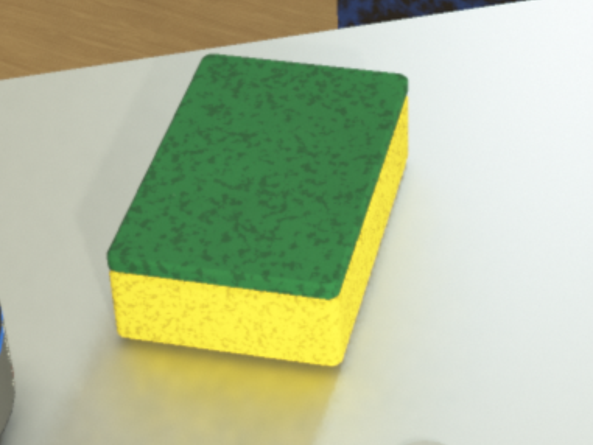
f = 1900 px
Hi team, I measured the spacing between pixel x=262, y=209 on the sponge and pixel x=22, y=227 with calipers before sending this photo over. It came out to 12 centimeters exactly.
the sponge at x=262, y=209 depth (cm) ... 73
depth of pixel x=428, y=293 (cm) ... 75
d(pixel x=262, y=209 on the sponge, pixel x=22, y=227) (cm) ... 12
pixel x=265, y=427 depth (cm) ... 70
